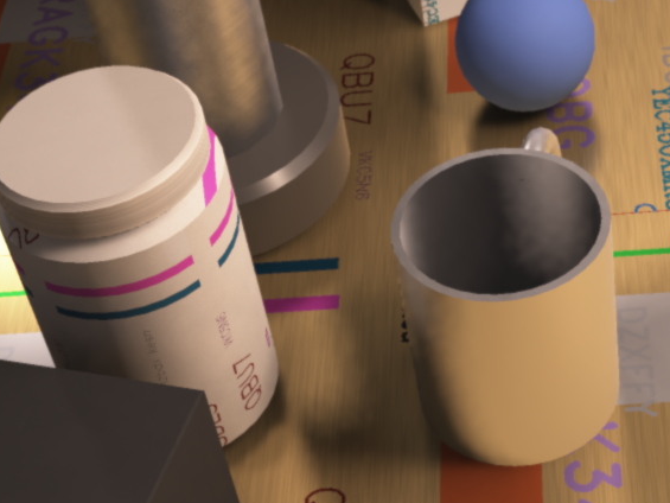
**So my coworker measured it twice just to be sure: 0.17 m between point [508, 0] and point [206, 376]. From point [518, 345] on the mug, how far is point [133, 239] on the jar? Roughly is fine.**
~0.1 m

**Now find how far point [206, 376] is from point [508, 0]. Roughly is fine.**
0.17 m

